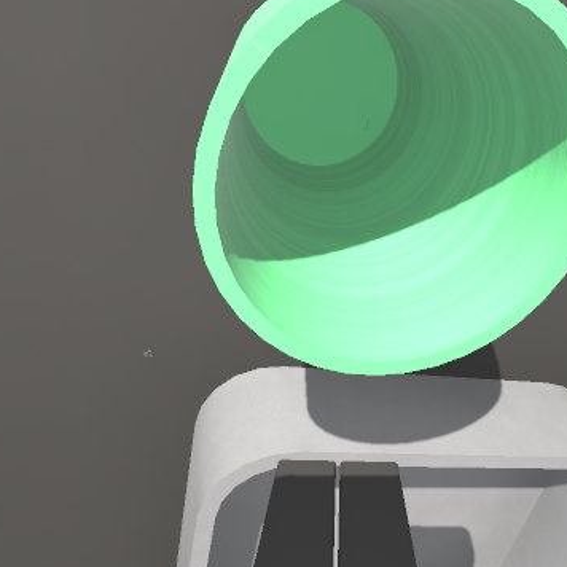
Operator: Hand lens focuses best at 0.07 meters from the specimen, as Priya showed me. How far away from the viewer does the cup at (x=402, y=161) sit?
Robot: 0.16 meters
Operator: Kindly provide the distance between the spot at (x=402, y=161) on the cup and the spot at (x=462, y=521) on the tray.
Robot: 0.18 meters
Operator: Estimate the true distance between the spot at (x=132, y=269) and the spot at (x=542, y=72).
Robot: 0.13 meters
